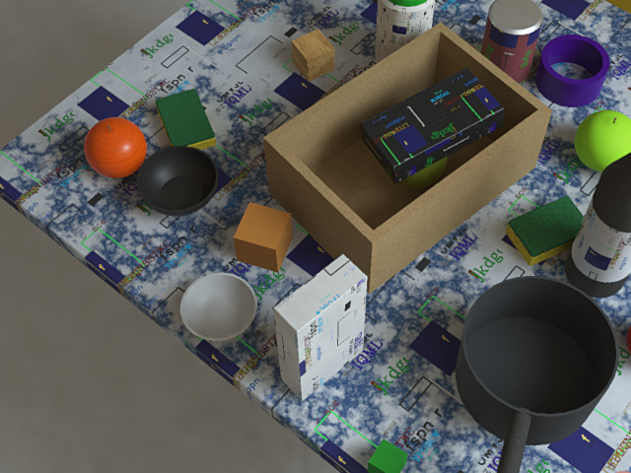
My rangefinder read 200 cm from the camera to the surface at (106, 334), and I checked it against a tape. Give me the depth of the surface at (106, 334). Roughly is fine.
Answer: 200 cm
